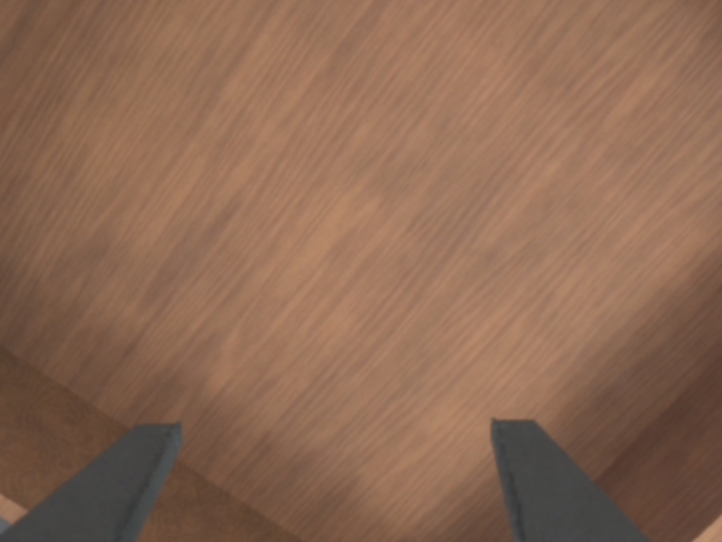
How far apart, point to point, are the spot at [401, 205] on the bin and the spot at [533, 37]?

Around 77 millimetres.

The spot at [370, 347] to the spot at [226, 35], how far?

Around 131 millimetres.

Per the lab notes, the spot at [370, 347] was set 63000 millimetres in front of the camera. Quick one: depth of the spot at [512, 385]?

Around 326 millimetres.

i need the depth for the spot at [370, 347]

63000 millimetres can't be right. It looks like about 324 millimetres.

